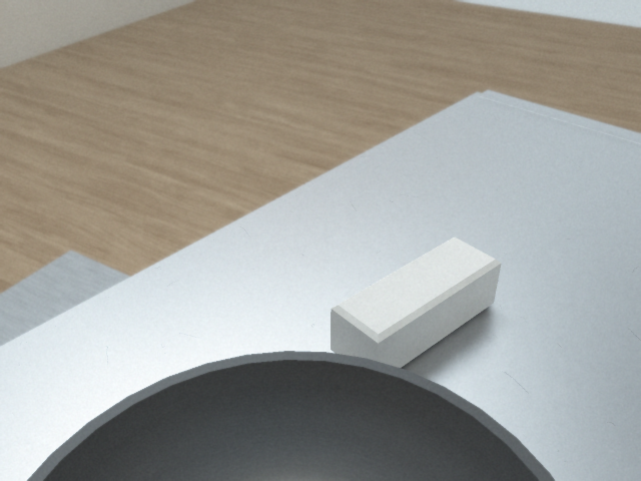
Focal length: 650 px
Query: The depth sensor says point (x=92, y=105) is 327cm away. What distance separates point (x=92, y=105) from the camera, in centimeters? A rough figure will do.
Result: 327
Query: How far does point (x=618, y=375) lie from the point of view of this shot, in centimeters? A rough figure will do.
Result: 20
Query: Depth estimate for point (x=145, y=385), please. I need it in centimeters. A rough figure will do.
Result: 19
